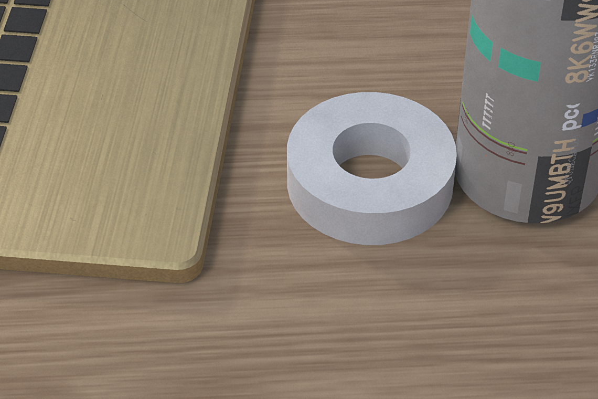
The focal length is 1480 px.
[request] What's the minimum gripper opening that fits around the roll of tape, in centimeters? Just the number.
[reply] 6.8
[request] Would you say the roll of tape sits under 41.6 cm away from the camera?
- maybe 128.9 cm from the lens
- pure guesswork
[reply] no
